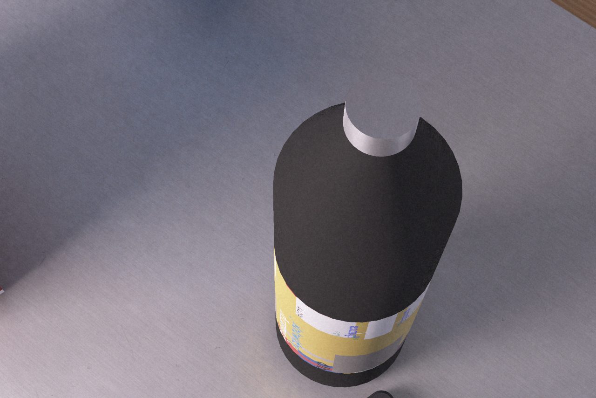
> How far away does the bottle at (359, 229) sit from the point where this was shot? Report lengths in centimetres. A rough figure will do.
44 cm.
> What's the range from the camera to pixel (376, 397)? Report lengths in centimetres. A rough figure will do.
66 cm.
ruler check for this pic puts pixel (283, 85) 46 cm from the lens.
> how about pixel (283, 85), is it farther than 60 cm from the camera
No.
